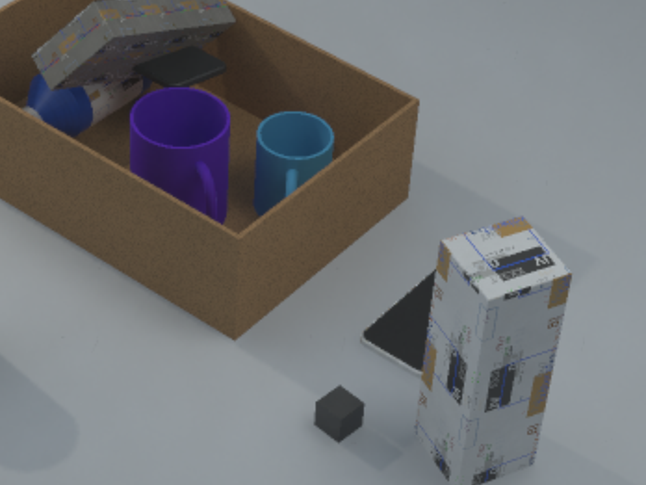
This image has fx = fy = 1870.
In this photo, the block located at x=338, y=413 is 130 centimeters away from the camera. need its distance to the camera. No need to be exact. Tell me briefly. 130 centimeters from the camera.
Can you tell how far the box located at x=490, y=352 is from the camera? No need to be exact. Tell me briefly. 120 centimeters from the camera.
